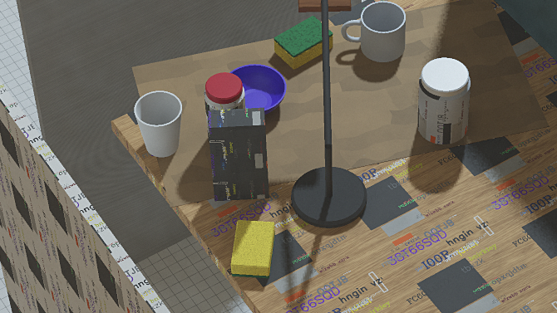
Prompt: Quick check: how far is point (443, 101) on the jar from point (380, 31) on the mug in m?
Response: Roughly 0.32 meters.

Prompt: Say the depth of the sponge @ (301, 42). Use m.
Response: I'd estimate 3.5 meters.

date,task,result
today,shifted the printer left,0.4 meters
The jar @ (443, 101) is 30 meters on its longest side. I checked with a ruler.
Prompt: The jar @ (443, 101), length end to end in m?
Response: 30 meters can't be right. It looks like about 0.16 meters.

